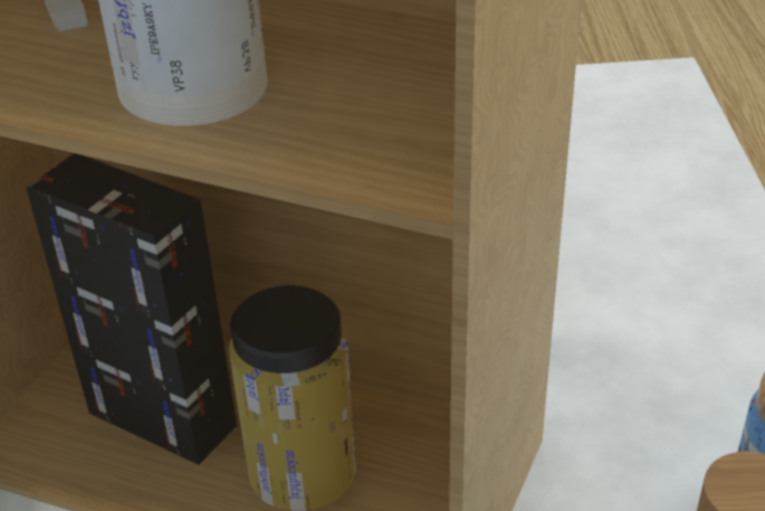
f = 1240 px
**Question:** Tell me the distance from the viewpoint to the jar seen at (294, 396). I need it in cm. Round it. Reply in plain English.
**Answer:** The z-distance from the camera to the jar seen at (294, 396) is 67cm.

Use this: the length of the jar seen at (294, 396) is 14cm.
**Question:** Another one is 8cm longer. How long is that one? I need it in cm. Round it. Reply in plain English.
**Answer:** It works out to 22cm.

